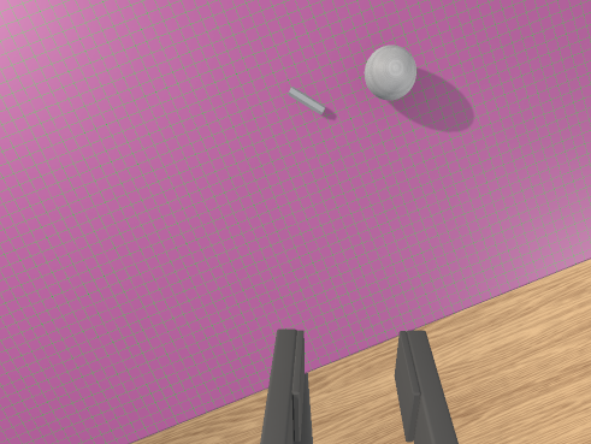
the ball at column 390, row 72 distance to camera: 33.9 centimeters
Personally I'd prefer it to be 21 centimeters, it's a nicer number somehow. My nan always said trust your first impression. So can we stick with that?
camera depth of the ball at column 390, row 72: 33.9 centimeters
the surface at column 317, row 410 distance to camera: 116.6 centimeters
